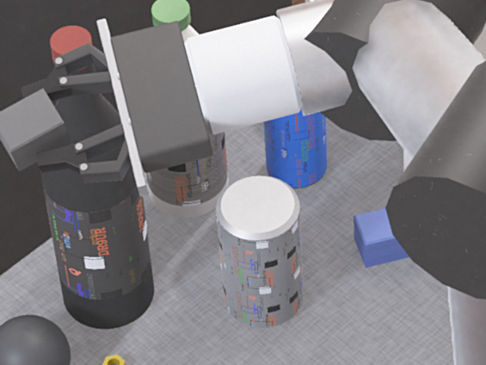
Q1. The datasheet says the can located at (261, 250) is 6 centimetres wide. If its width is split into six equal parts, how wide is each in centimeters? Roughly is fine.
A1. 1

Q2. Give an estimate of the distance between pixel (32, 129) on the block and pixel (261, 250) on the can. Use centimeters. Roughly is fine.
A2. 31

